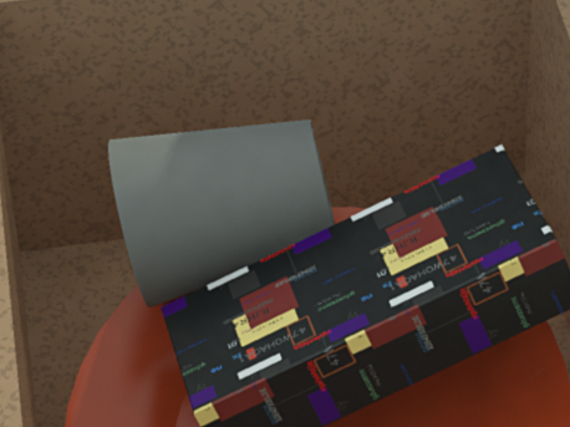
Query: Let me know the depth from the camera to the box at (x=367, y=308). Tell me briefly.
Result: Estimated at 1.085 m.
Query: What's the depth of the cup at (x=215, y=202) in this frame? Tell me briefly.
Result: I'd say 1.129 m.
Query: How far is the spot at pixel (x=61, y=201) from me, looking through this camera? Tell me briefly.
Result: Depth: 1.313 m.
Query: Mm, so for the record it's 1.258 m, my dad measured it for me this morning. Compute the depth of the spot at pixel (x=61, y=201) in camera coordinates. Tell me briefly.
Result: That's 1.258 m.
